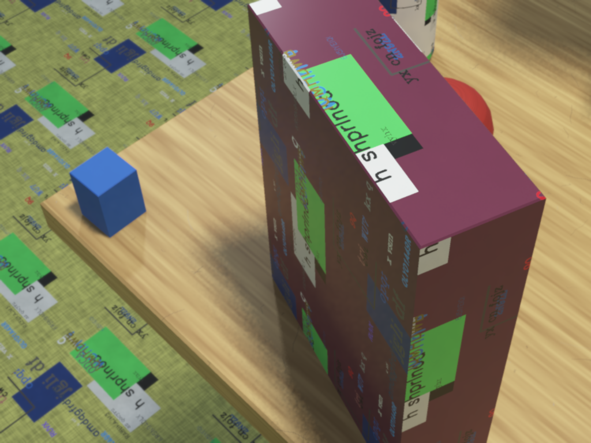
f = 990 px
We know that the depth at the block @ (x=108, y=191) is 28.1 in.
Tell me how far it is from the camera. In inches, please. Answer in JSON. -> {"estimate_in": 28.1}
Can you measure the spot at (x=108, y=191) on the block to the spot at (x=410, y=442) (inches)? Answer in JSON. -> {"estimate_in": 11.5}
